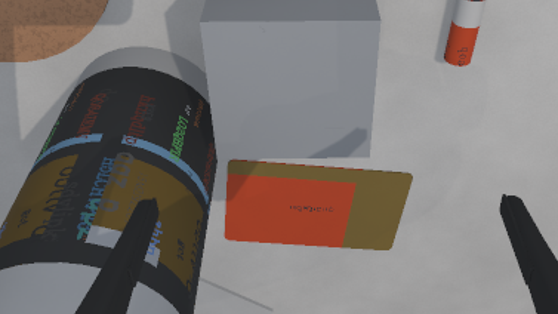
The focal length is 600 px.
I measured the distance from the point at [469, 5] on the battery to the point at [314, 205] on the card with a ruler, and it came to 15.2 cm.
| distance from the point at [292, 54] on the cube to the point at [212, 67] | 3 cm. |
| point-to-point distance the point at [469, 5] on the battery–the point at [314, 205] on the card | 15.2 cm. |
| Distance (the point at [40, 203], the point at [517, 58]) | 22.4 cm. |
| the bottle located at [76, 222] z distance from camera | 20.3 cm. |
